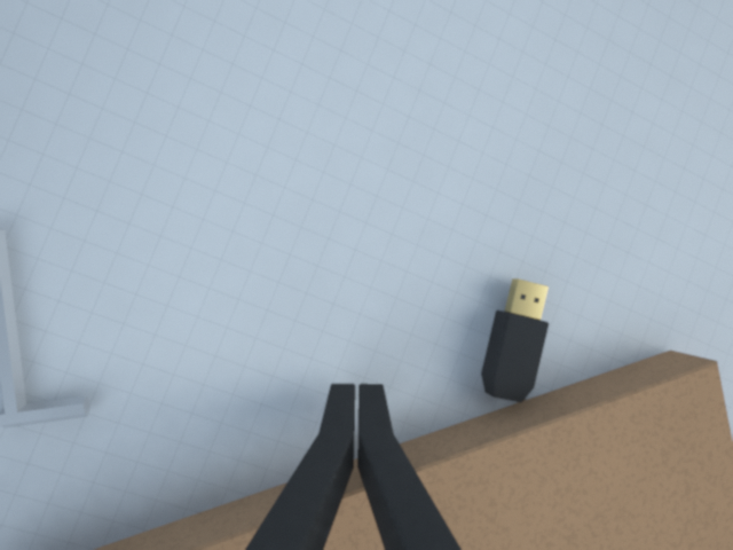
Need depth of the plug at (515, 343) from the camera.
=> Estimated at 180 millimeters.
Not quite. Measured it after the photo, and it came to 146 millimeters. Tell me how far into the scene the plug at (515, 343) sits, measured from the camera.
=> 146 millimeters.
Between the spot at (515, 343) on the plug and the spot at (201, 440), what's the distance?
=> Straight line: 87 millimeters.
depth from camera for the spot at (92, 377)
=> That's 131 millimeters.
